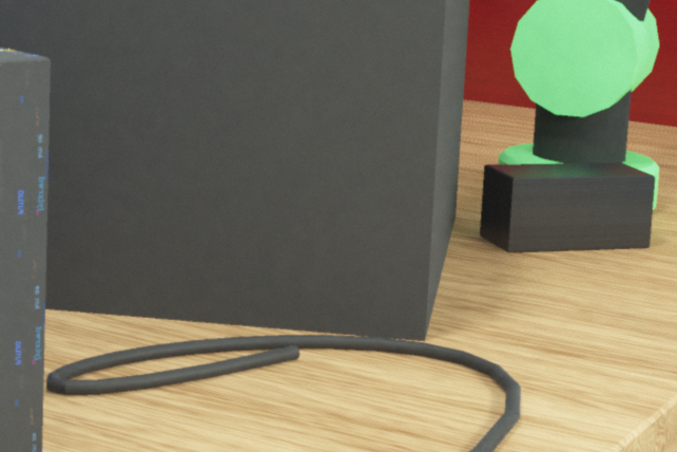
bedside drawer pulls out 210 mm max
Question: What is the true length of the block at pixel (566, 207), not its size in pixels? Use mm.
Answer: 109 mm.

